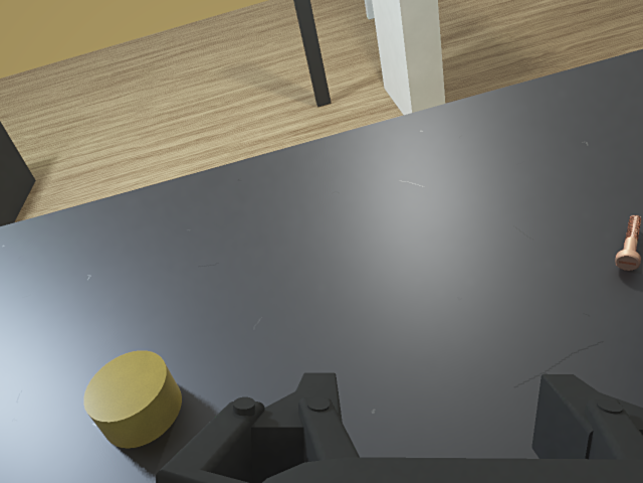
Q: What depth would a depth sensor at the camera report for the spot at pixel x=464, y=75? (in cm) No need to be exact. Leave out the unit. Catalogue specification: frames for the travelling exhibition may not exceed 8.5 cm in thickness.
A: 245
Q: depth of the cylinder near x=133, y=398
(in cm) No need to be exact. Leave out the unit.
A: 27
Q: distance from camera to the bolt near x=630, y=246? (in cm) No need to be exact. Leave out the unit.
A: 31
